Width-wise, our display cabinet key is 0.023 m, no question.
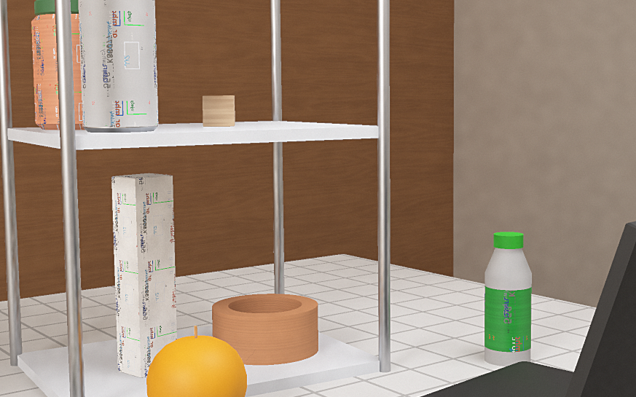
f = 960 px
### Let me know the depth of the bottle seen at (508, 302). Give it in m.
0.956

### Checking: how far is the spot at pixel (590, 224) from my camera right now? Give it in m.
4.483

